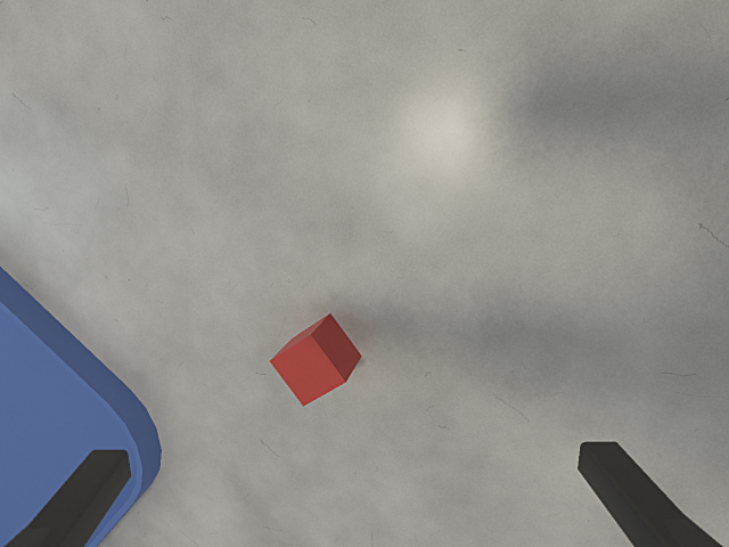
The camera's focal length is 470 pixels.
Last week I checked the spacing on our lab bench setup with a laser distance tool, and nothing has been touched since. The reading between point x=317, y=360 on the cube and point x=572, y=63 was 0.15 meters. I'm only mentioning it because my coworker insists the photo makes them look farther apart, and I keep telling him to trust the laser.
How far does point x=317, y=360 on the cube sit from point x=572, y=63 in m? 0.15 meters
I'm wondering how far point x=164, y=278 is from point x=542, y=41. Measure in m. around 0.203 meters
